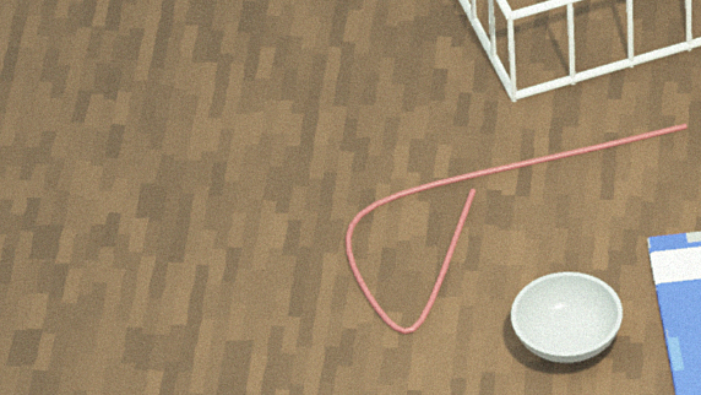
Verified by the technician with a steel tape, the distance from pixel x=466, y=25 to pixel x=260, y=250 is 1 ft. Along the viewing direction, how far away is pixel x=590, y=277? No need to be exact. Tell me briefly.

It's 11 ft away.

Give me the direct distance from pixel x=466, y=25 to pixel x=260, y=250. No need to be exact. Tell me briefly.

Using the given value, 1 ft.

